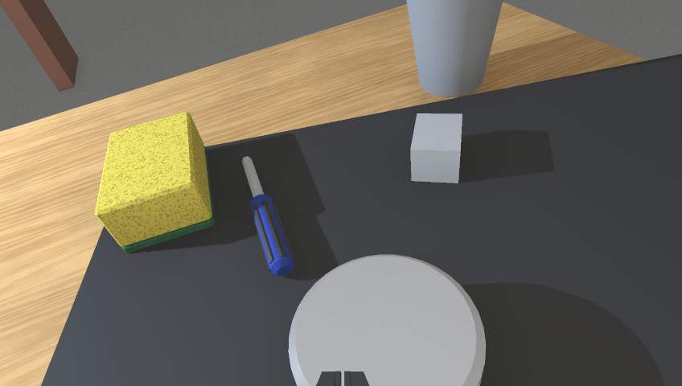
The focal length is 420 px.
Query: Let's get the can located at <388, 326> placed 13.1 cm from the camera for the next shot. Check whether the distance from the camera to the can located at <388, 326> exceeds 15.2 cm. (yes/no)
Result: yes
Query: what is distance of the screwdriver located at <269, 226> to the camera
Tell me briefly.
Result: It's 26.1 cm away.
